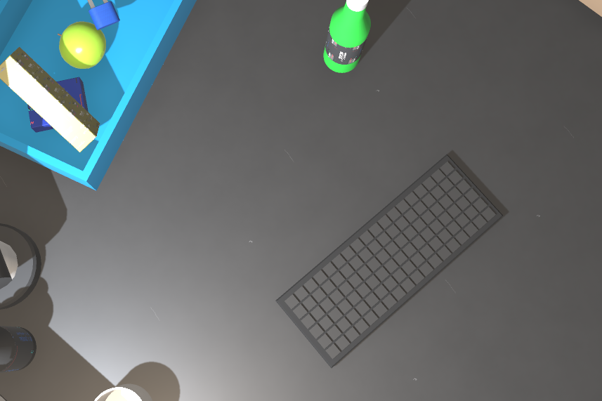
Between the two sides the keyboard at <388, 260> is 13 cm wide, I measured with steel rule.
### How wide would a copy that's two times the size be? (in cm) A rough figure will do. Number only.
26

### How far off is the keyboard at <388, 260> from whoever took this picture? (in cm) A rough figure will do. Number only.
122

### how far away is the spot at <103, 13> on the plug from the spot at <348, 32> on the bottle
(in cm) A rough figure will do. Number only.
39

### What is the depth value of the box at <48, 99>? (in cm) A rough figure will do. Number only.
115

